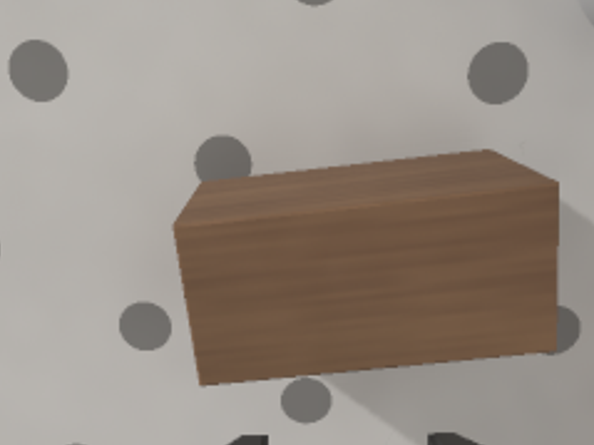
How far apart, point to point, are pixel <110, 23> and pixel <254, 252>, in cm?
7.7
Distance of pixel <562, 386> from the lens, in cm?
20
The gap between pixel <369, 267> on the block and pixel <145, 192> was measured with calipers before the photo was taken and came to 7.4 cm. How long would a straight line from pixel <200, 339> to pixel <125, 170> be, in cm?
6.2
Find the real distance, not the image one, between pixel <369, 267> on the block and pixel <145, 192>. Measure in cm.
7.4
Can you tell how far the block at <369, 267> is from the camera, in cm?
13.8
